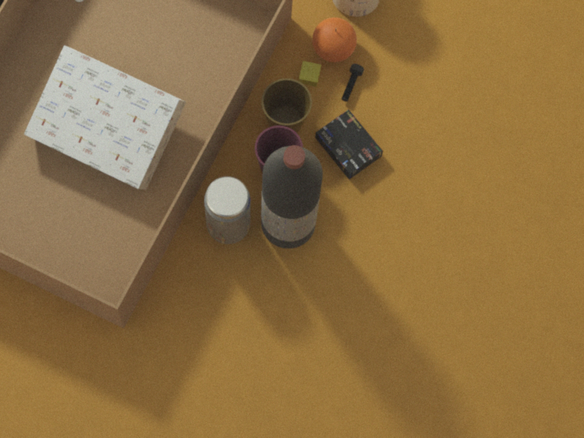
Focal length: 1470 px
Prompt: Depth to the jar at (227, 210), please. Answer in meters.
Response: The distance from the camera to the jar at (227, 210) is 2.22 metres.

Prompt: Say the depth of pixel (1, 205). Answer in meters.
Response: Measured from the camera, pixel (1, 205) is 2.36 metres away.

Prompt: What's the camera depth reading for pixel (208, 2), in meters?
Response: In camera coordinates, pixel (208, 2) has a depth of 2.48 metres.

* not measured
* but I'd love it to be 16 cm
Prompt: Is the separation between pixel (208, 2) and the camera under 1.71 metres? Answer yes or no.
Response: No.

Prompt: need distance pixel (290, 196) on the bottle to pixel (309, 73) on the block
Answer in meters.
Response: Going straight from pixel (290, 196) on the bottle to pixel (309, 73) on the block covers 0.37 metres.

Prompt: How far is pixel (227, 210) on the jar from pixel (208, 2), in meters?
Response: Pixel (227, 210) on the jar and pixel (208, 2) are 0.44 metres apart.

